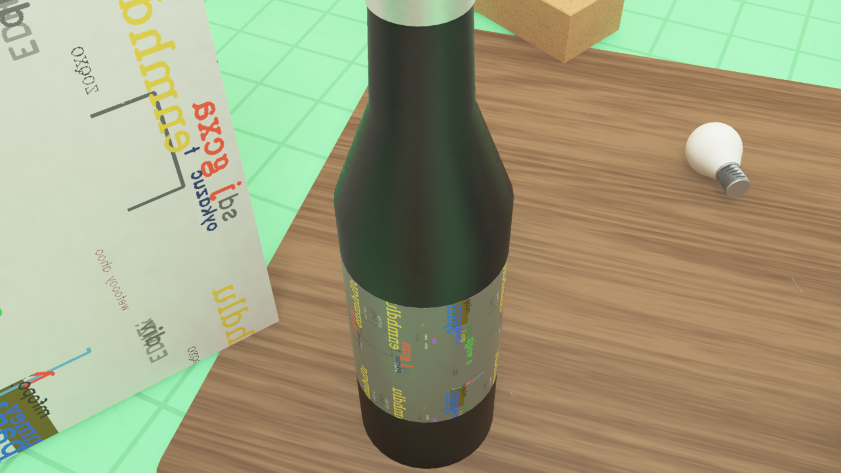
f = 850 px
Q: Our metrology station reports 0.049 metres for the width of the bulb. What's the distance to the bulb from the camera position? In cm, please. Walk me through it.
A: Real size = 4.9 cm (as stated)
Edge pixels: (692, 132), (743, 172)
Apparent size = sqrt((743 - 692)**2 + (172 - 132)**2) = 65 px
Distance = focal length * real size / apparent size = 850 * 4.9 / 65 = 64.1 cm
